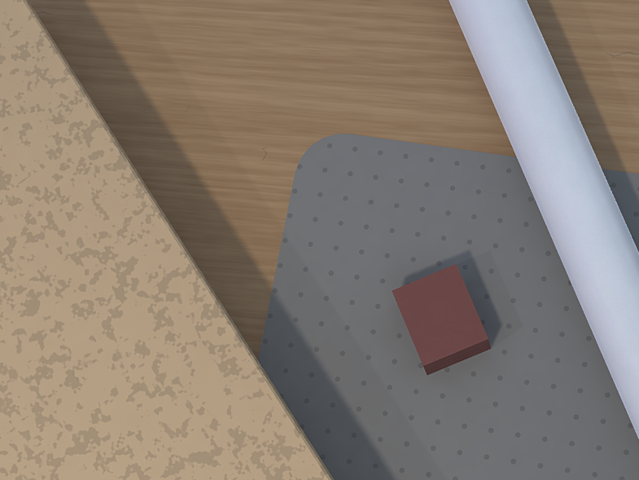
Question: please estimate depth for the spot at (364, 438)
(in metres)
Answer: 0.754 meters

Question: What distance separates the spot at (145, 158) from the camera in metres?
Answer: 0.792 meters

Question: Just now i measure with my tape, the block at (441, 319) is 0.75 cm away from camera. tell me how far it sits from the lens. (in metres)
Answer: I think there's been a mix-up: it looks like 0.746 meters, not 0.75 cm.

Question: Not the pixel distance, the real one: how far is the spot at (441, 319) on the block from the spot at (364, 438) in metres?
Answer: 0.049 meters

